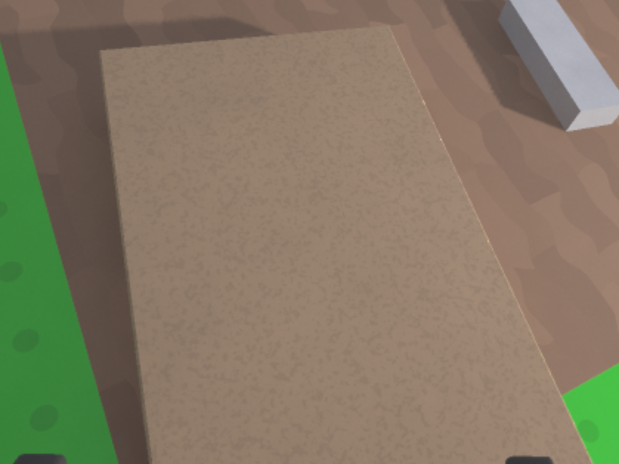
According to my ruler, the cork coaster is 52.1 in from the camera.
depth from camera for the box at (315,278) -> about 6 in
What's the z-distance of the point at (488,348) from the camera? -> about 5.8 in
